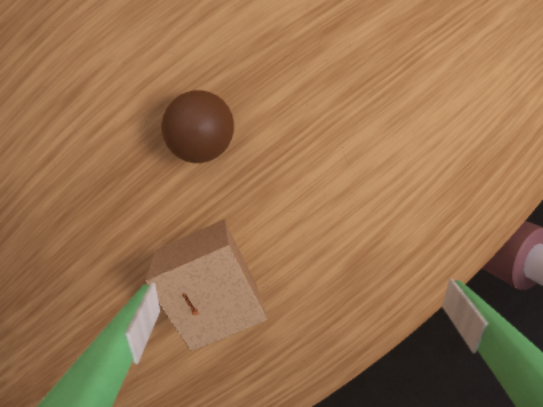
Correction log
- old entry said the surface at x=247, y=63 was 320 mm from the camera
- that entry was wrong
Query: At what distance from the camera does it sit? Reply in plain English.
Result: 280 mm from the camera.
